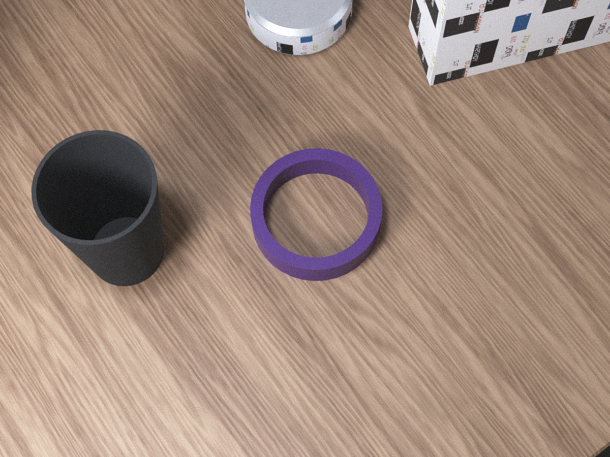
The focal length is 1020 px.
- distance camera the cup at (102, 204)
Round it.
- I'd estimate 29 in.
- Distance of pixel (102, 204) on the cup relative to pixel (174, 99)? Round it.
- About 4 in apart.
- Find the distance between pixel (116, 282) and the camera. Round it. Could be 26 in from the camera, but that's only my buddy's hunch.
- About 28 in from the camera.
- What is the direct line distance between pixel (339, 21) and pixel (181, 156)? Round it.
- Roughly 6 in in a straight line.
